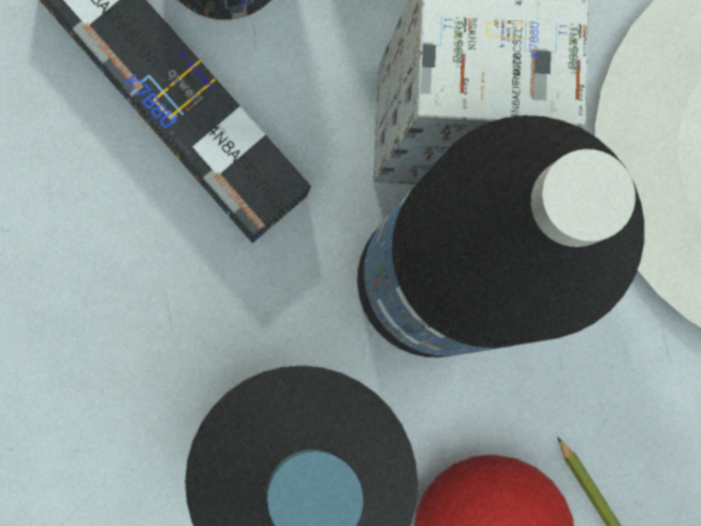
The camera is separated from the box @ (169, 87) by 681 mm.
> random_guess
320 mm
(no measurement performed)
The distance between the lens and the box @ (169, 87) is 681 mm.
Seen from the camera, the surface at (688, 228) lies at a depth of 732 mm.
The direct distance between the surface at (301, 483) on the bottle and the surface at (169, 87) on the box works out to 340 mm.
